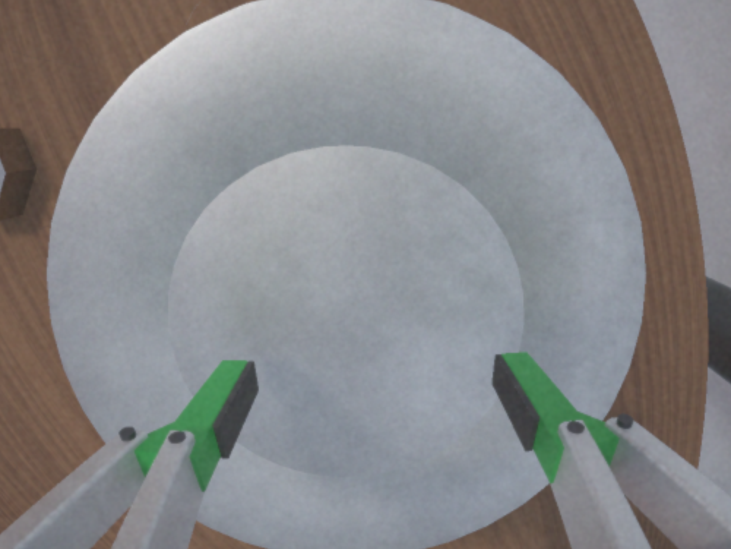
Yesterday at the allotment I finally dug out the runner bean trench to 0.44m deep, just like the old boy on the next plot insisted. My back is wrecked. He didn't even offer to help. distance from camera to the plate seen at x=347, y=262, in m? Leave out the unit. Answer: 0.142
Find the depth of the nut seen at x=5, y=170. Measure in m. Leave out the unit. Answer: 0.109
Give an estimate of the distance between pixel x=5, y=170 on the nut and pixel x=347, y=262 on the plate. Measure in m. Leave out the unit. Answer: 0.141
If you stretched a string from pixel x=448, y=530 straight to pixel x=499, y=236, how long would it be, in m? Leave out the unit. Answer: 0.144
